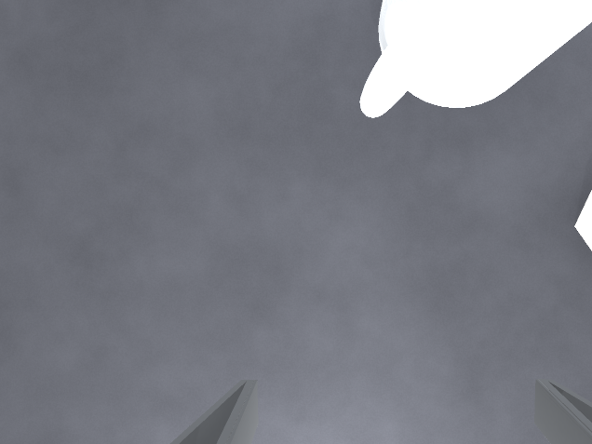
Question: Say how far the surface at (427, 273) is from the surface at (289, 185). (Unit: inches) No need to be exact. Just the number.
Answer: 3

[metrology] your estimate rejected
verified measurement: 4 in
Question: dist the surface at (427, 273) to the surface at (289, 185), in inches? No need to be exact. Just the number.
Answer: 4

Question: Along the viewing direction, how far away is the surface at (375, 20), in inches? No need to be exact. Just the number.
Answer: 11

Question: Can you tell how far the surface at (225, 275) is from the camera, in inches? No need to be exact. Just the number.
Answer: 11

